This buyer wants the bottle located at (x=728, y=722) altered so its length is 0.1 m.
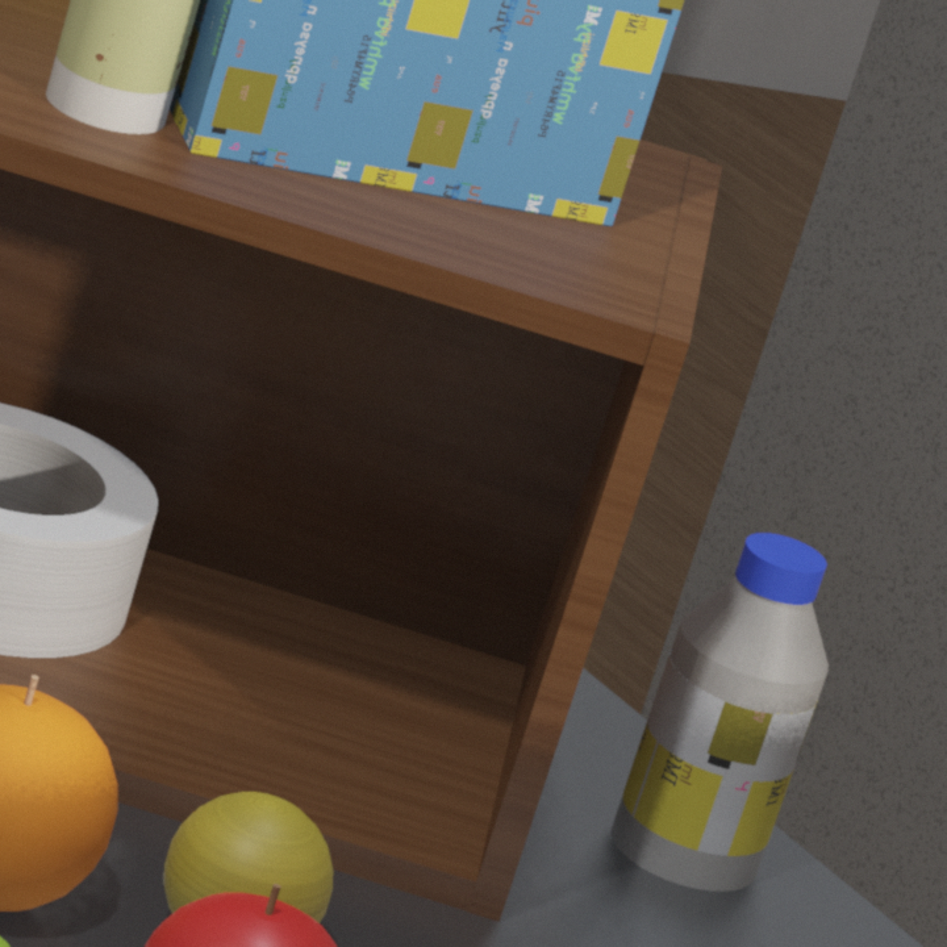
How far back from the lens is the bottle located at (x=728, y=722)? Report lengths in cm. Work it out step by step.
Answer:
Actual size ≈ 13.2 cm
Edge pixels: (674, 882), (790, 538)
Size in pixels = √((790 − 674)² + (882 − 538)²) = 363 px
Focal length ≈ 5280 px
Distance = focal length × actual size ÷ size in pixels = 5280 × 13.2 ÷ 363 = 192.0 cm
